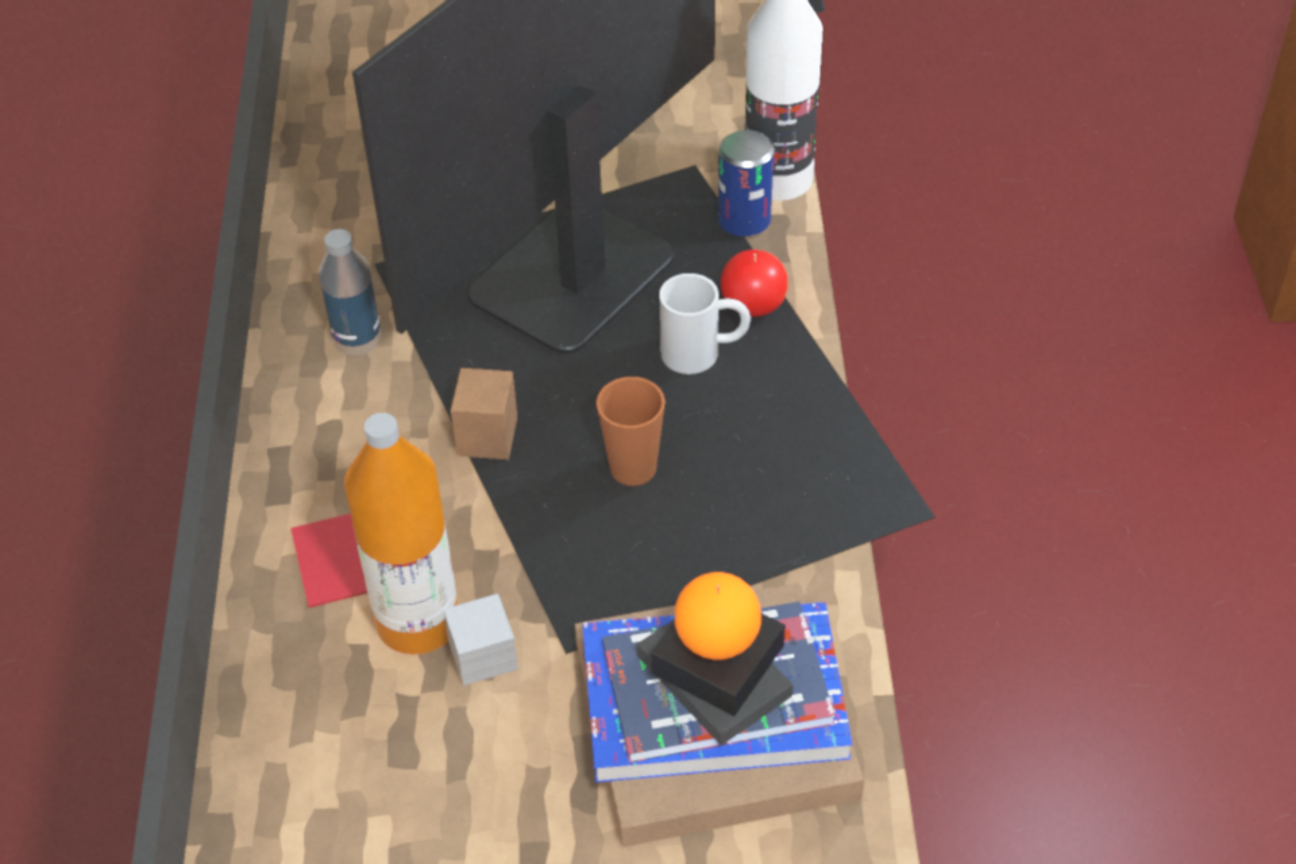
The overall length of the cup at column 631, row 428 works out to 0.12 metres.
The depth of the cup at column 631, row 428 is 2.05 metres.
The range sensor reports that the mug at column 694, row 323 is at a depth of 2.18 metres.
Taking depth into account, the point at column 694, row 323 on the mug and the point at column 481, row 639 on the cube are 0.46 metres apart.
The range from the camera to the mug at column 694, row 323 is 2.18 metres.
